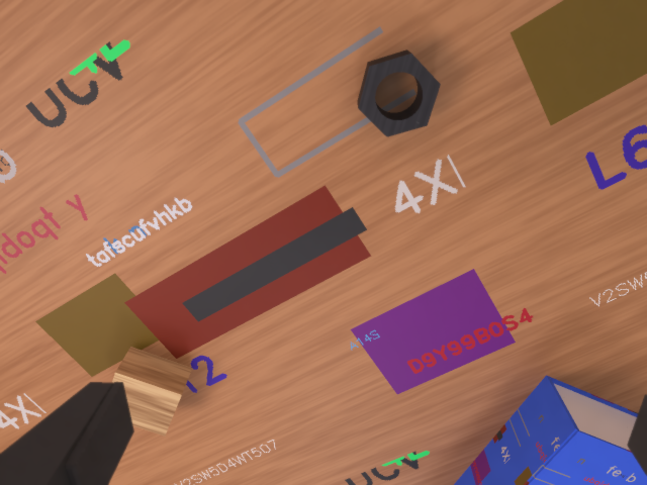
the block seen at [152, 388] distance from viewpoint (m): 0.233
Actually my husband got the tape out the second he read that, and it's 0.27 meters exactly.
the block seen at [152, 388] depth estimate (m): 0.27
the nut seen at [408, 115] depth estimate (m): 0.213
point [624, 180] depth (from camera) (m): 0.235
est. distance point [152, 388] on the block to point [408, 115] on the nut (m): 0.192
